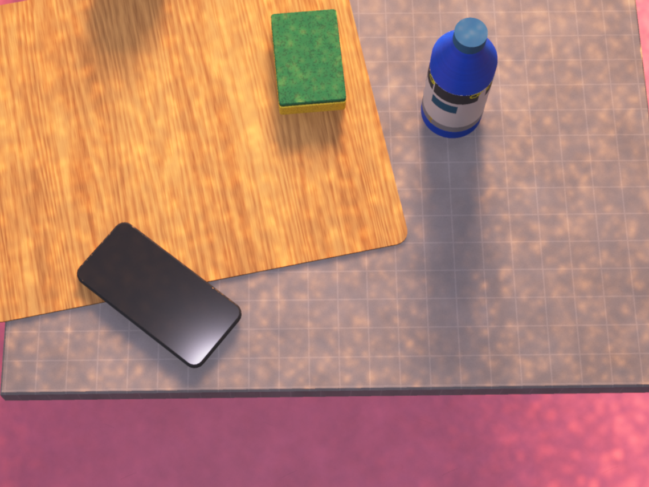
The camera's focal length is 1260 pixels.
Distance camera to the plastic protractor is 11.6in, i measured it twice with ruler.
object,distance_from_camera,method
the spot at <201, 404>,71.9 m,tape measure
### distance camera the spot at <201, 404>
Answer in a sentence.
That 71.9 m doesn't fit this picture. I'd estimate 71.9in.

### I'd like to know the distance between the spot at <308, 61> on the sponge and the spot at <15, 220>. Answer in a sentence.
The distance is about 12.9in.

